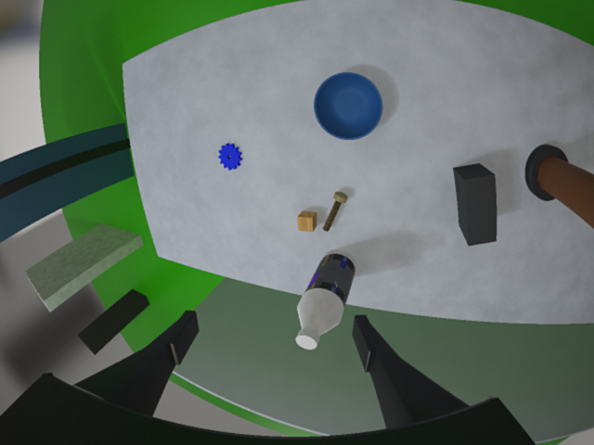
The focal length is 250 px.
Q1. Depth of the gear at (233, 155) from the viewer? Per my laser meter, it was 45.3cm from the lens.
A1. 45.3cm

